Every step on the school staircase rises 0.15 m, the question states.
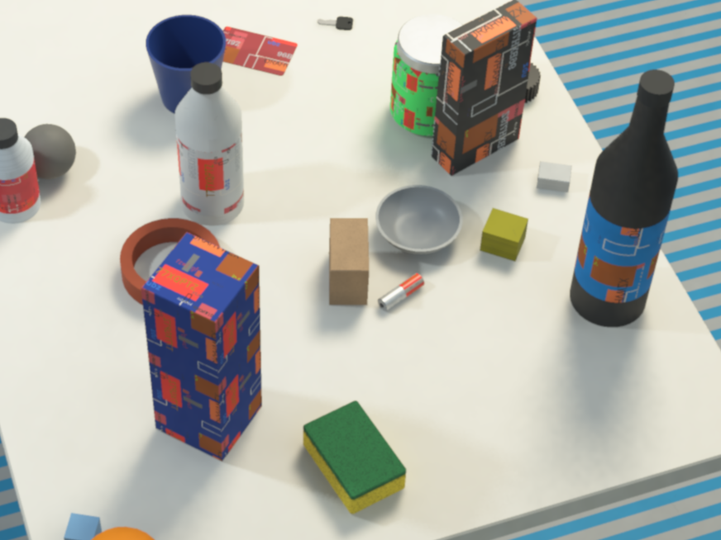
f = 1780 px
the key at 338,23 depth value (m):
1.98
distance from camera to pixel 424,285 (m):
1.76
